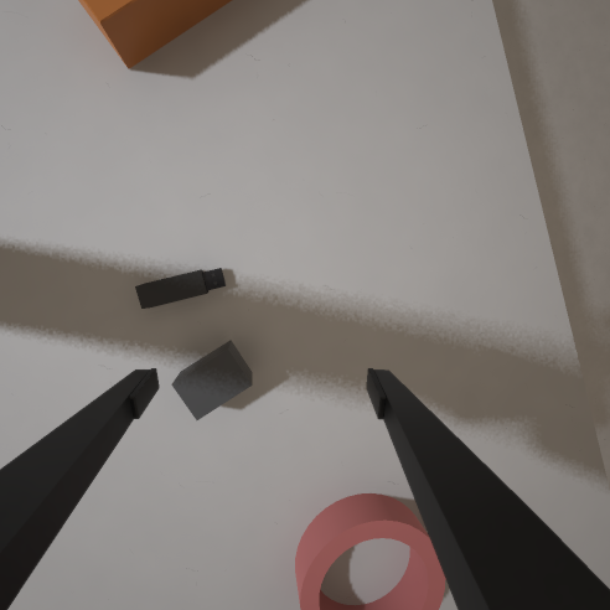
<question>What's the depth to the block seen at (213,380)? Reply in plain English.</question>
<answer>In camera coordinates, the block seen at (213,380) has a depth of 17.8 centimeters.</answer>
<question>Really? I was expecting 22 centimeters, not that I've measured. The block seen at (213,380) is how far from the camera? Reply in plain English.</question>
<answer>In camera coordinates, the block seen at (213,380) has a depth of 17.8 centimeters.</answer>
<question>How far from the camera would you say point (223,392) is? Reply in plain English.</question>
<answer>The range from the camera to point (223,392) is 18 centimeters.</answer>
